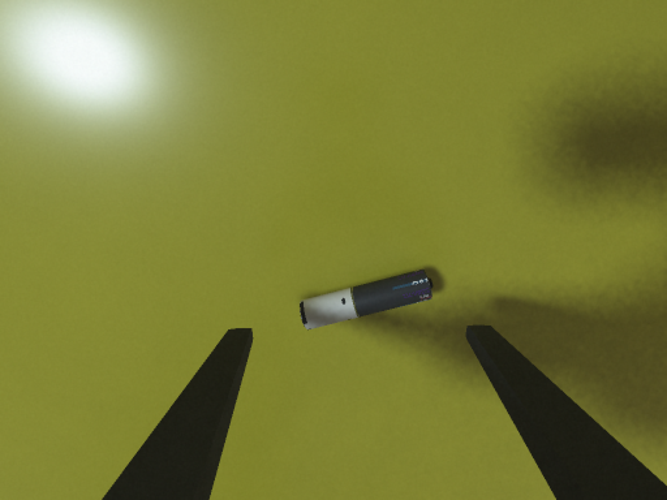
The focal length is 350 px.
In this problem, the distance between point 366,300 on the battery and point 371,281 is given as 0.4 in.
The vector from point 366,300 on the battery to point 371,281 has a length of 0.4 in.
